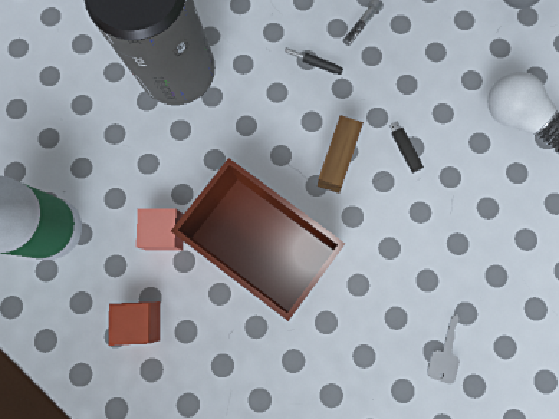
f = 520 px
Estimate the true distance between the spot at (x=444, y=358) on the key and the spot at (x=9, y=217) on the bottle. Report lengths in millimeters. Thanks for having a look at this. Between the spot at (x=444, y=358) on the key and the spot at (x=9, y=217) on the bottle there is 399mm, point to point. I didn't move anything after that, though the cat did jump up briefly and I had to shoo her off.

399

